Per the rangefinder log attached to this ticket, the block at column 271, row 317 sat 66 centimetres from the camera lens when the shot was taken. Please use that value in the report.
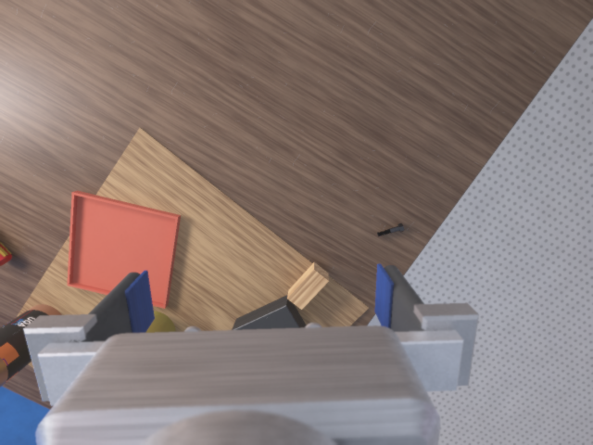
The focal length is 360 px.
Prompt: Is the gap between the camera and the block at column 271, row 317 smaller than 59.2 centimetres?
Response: nope

